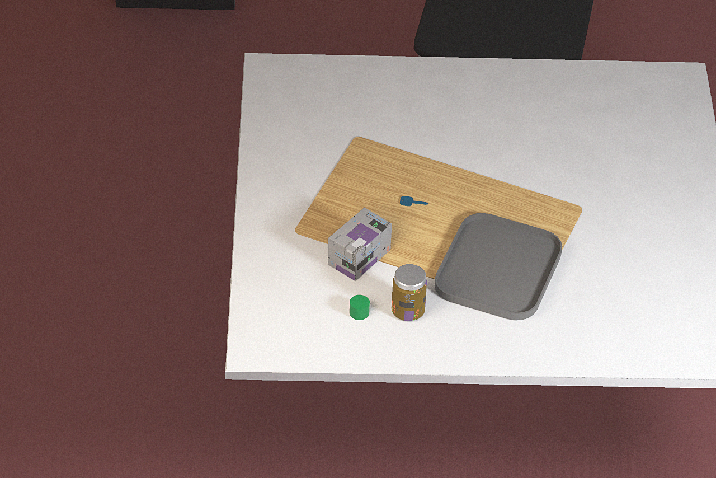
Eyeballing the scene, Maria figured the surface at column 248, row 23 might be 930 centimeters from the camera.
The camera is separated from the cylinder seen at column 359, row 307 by 415 centimeters.
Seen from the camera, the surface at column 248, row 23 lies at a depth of 625 centimeters.
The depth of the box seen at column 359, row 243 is 420 centimeters.
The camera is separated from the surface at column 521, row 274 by 426 centimeters.
